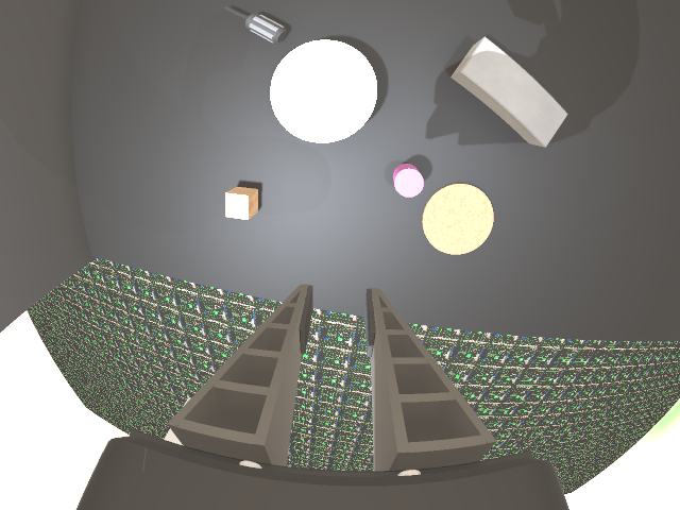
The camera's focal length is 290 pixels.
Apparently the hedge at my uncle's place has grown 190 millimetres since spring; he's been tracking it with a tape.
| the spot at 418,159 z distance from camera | 304 millimetres |
